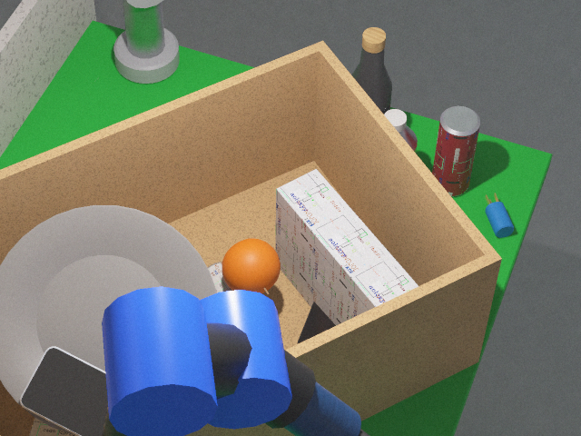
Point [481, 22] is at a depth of 3.2 metres.
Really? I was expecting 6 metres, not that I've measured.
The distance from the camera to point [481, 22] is 3.2 metres.
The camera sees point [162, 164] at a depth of 1.8 metres.
